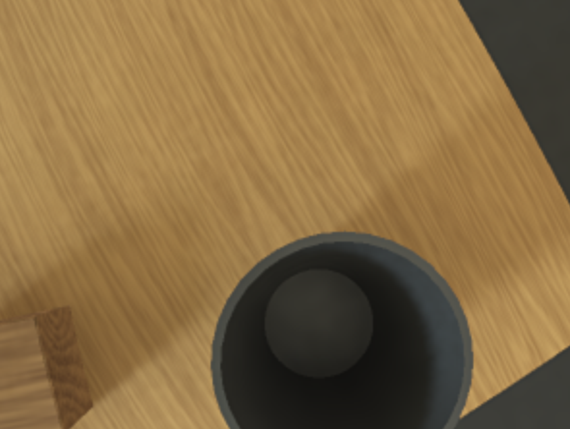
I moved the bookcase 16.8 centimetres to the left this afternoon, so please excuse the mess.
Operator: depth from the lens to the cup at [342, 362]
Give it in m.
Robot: 0.306 meters
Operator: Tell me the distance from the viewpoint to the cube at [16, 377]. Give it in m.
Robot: 0.258 meters
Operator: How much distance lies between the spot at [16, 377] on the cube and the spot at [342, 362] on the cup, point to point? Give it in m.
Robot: 0.151 meters
